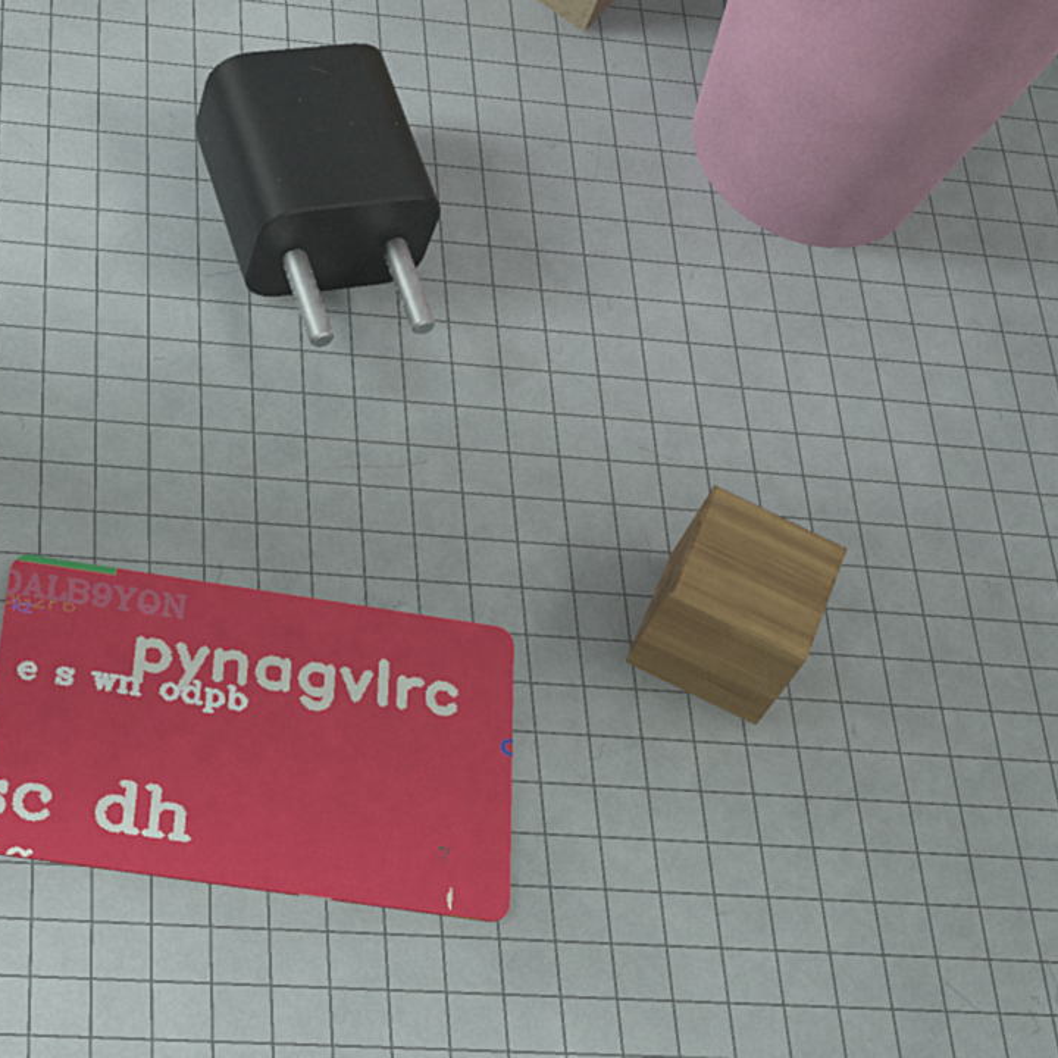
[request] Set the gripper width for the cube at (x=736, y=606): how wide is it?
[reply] That'd be about 2.6 cm.
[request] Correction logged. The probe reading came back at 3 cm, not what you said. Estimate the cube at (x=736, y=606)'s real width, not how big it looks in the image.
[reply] It's 3 cm.
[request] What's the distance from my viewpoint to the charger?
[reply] 49.4 cm from the camera.
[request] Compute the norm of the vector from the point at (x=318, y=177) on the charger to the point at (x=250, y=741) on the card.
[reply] 11.6 cm
